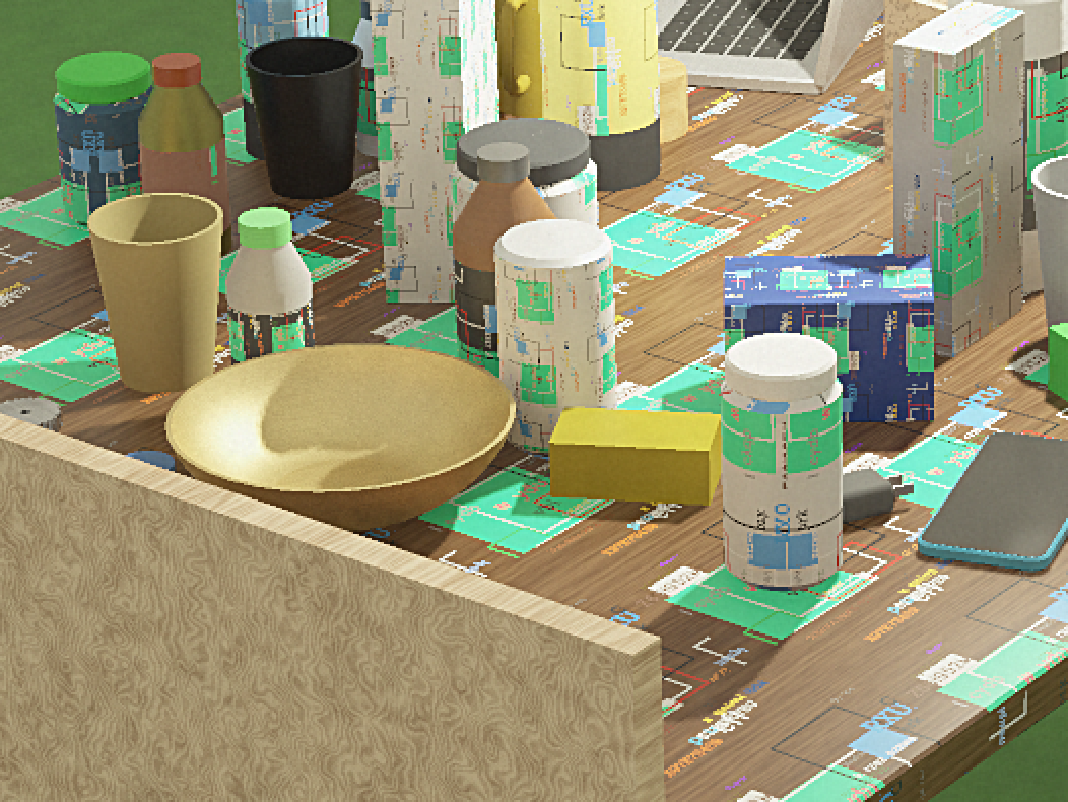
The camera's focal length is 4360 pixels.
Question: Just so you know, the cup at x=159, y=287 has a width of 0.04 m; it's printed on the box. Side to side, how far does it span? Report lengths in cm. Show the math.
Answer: True size = 4.0 cm (given)
No estimate is needed, so the answer is 4.0 cm.
